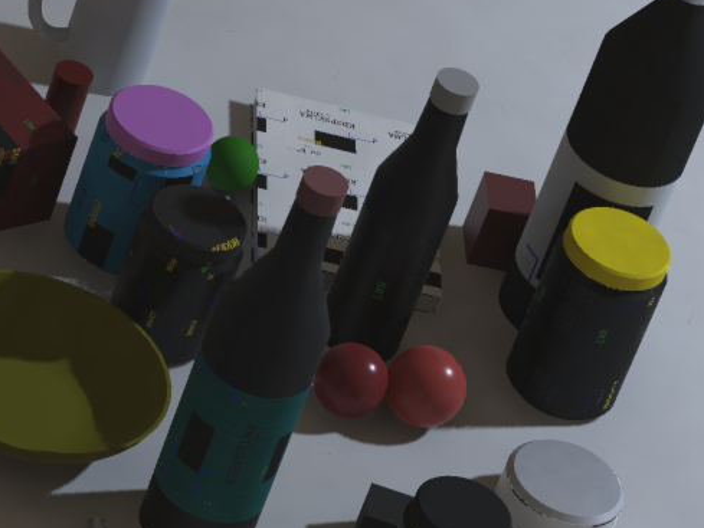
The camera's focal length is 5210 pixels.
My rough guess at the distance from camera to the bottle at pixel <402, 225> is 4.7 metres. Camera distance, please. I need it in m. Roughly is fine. approximately 3.6 metres
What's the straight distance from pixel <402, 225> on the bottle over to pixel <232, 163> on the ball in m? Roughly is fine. approximately 0.2 metres
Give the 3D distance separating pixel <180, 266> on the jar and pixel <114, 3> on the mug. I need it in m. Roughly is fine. approximately 0.3 metres
